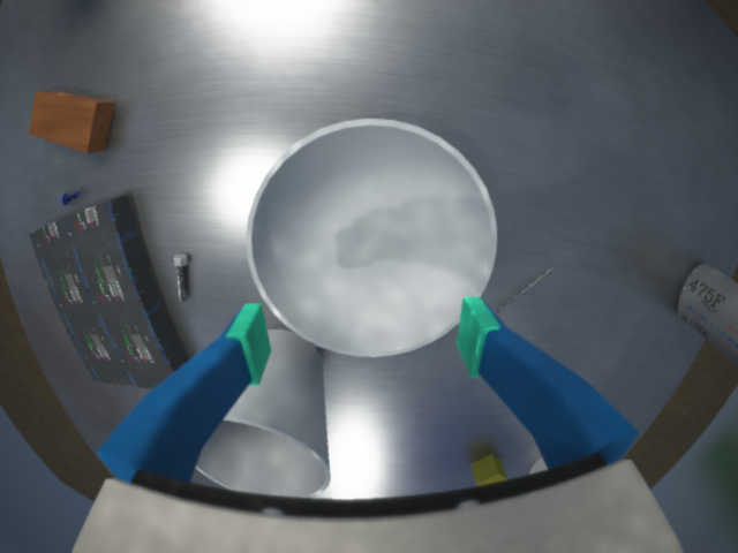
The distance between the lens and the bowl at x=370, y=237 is 18.2 cm.
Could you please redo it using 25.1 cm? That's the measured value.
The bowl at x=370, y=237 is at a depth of 25.1 cm.
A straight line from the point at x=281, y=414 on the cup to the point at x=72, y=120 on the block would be 32.5 cm long.
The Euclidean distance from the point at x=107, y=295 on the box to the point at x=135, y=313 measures 4 cm.
